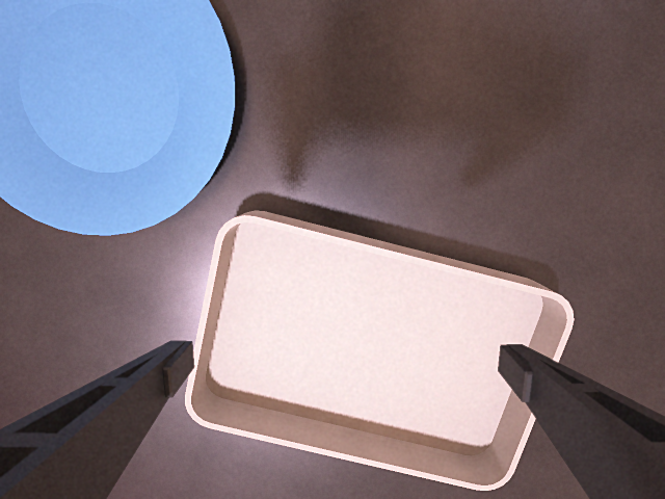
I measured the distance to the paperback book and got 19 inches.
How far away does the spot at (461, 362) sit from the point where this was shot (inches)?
Estimated at 9.4 inches.
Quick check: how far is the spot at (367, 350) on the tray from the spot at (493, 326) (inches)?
I get 3.1 inches.
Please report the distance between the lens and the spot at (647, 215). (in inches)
That's 8.8 inches.
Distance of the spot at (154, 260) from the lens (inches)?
Roughly 9.1 inches.
